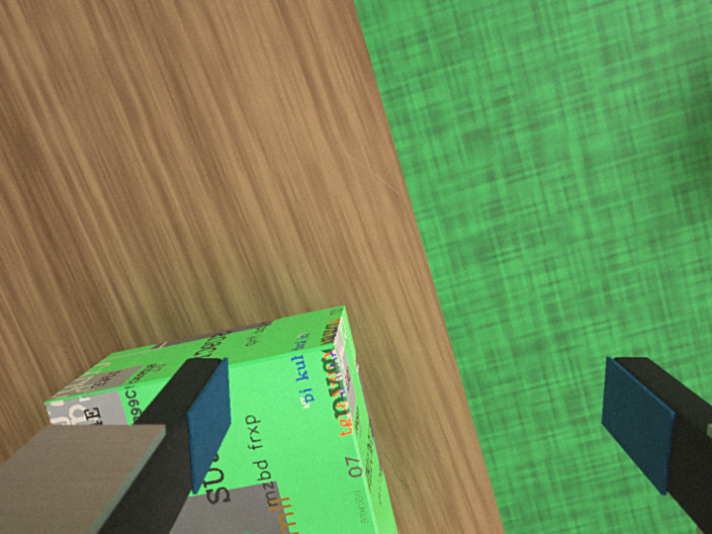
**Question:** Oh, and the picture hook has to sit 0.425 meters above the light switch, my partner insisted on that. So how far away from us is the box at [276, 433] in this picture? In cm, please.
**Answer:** 16.6

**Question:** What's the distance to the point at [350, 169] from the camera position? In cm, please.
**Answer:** 19.6

